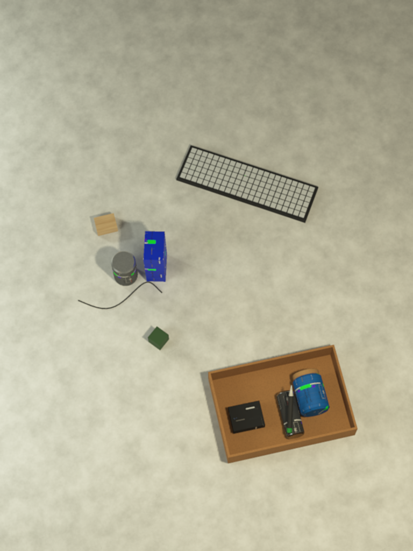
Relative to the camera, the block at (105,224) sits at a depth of 3.58 m.
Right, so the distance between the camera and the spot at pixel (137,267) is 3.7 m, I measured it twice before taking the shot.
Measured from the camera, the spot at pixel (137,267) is 3.7 m away.
